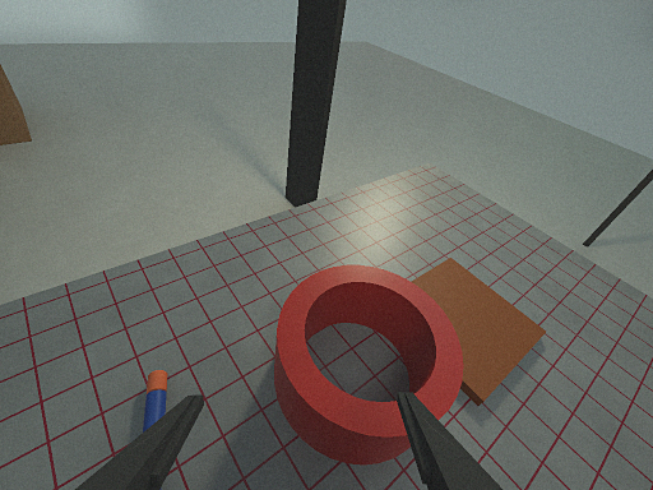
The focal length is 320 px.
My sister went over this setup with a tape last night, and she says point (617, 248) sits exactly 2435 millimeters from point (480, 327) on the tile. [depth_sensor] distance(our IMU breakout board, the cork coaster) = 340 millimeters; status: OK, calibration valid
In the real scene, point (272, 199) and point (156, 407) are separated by 1729 millimeters, point to point.
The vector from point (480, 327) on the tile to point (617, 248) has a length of 2435 millimeters.
